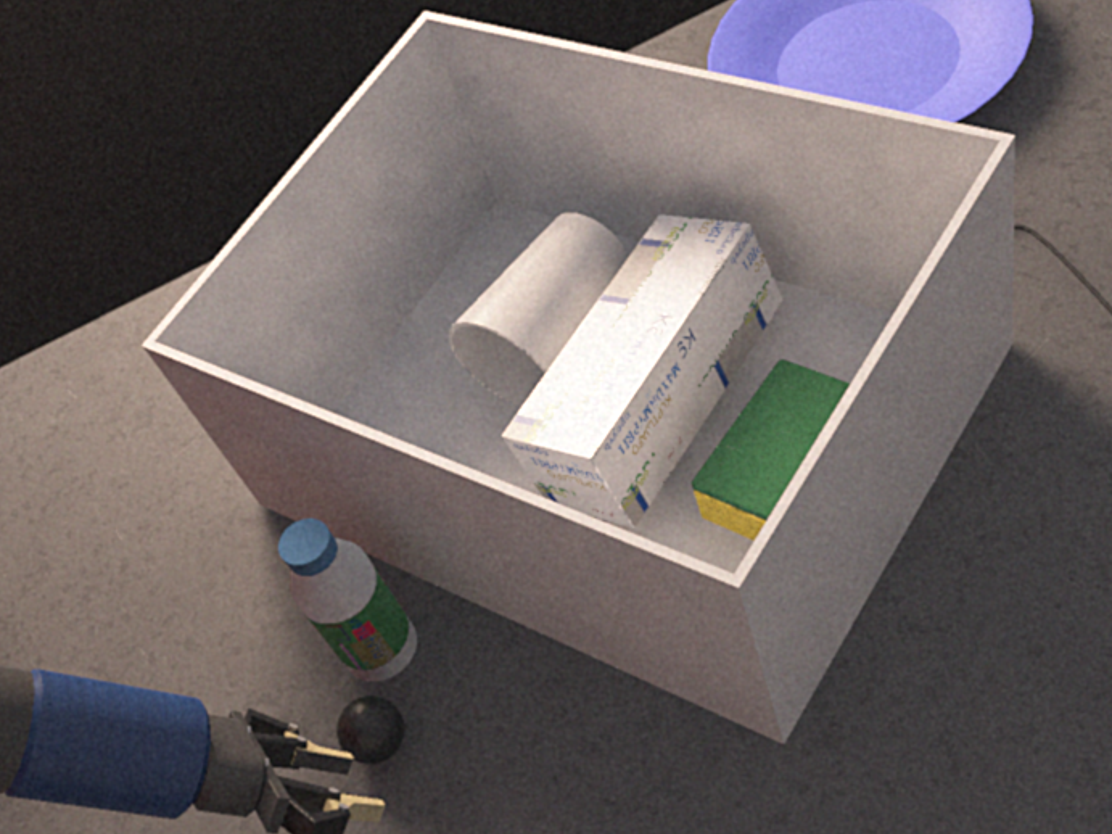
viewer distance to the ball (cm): 83
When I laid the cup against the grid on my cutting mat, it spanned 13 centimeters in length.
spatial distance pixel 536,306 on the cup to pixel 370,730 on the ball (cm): 28
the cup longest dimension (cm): 13
